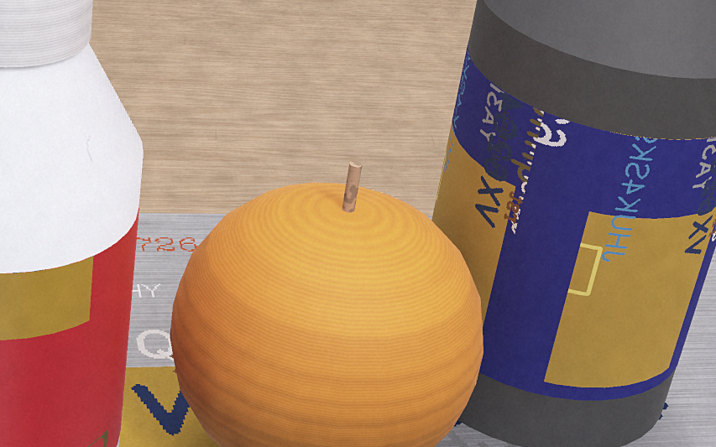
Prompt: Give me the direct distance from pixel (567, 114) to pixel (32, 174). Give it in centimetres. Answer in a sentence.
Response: The direct distance between pixel (567, 114) and pixel (32, 174) works out to 10.9 centimetres.

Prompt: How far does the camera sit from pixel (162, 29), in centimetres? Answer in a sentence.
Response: The camera is separated from pixel (162, 29) by 280.3 centimetres.

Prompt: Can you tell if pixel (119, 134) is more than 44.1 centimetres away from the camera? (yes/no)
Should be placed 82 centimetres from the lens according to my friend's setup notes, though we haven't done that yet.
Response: No.

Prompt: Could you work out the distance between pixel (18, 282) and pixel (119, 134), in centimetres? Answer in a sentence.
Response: The segment joining pixel (18, 282) and pixel (119, 134) has a length of 3 centimetres.

